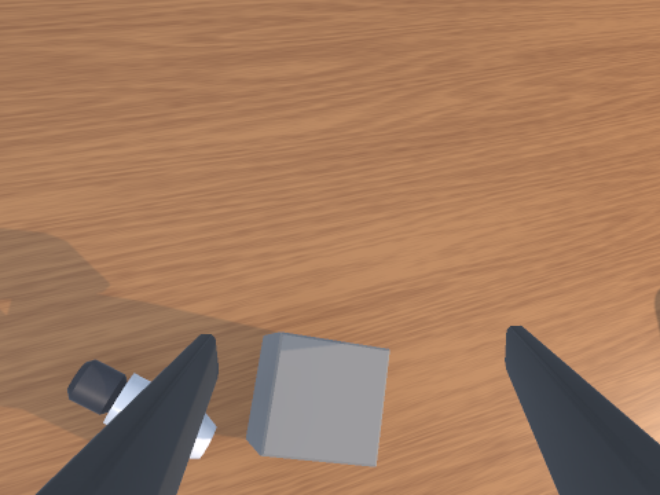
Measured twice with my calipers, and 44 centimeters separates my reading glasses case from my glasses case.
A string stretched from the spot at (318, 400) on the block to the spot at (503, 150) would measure 14 centimeters.
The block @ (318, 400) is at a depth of 16 centimeters.
